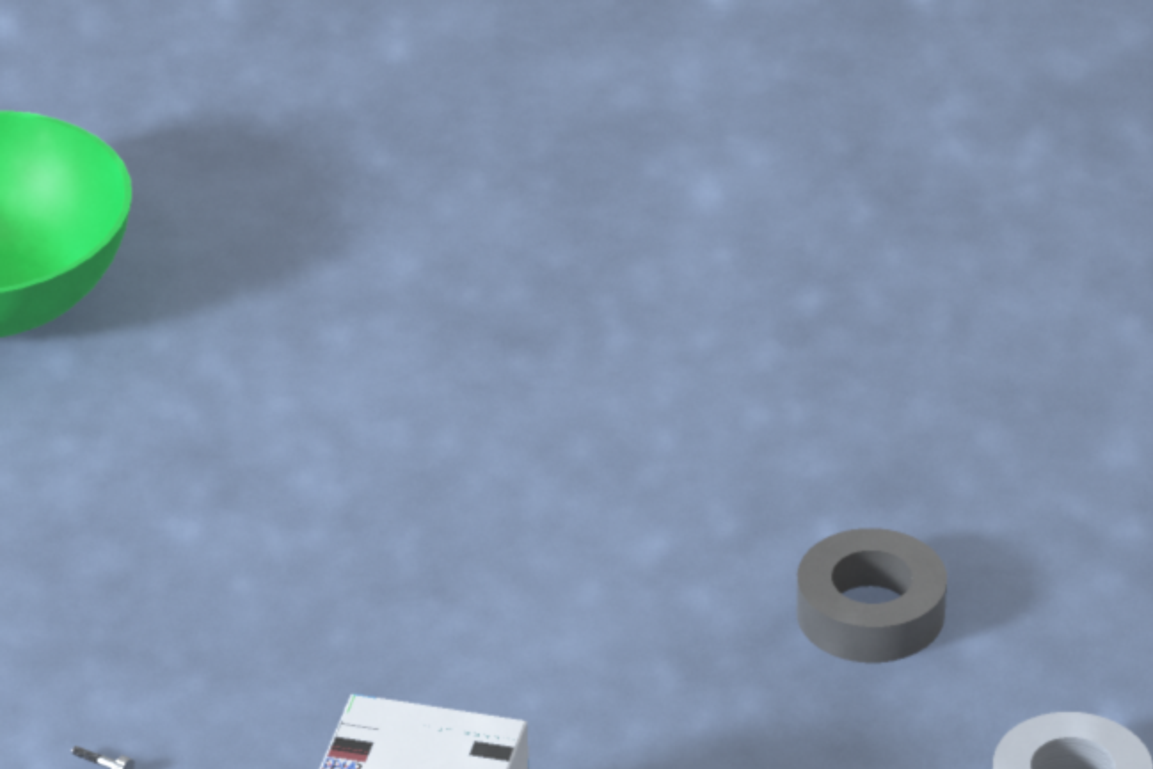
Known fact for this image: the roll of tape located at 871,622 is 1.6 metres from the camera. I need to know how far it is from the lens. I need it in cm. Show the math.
Distance = 160.0 cm (as stated)
Answer: 160.0 cm
